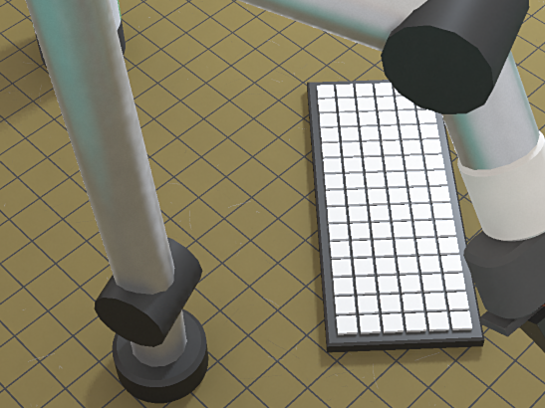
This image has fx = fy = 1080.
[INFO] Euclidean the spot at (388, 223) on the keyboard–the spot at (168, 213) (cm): 20
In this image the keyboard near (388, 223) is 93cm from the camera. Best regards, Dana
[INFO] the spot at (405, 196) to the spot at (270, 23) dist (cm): 26.9
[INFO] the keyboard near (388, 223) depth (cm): 93
